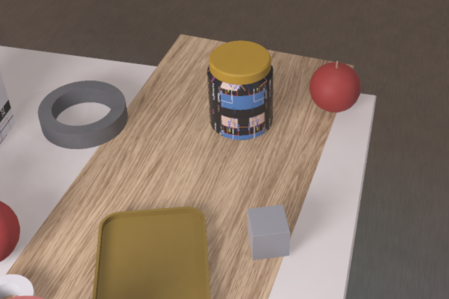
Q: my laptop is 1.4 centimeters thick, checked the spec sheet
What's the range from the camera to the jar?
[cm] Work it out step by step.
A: Actual size ≈ 12.1 cm
Endpoints: (240, 41), (240, 139)
Apparent size = 139 - 41 = 98 px
Focal length ≈ 710 px
Distance = focal length * actual size / apparent size = 710 * 12.1 / 98 = 87.7 cm
